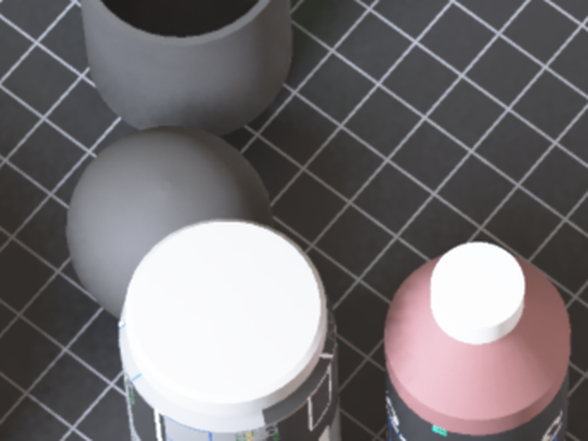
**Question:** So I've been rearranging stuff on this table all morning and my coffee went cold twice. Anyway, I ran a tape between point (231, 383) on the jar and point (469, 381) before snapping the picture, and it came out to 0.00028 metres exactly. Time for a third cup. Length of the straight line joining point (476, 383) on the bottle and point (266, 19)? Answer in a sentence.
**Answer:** I get 0.17 metres.

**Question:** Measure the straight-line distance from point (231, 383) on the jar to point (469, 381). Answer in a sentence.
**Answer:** Roughly 0.08 metres. The 0.00028 metres figure must have the wrong number or unit.

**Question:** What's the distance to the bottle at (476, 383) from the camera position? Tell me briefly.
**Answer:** Approximately 2.06 metres.

